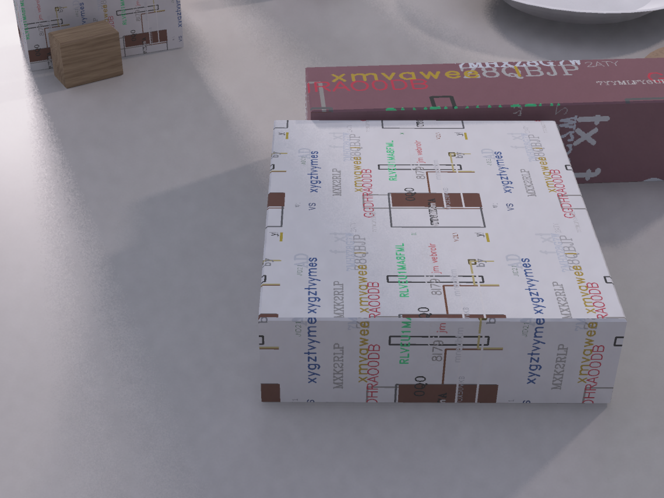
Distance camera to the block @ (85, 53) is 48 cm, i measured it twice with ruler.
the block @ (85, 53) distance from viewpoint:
48 cm.
